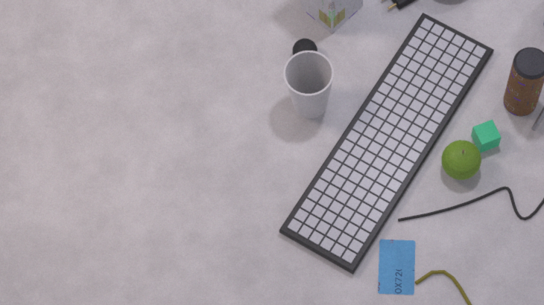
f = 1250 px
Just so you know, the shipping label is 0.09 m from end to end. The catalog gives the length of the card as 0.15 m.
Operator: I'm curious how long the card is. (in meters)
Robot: 0.15 m, as you mentioned.
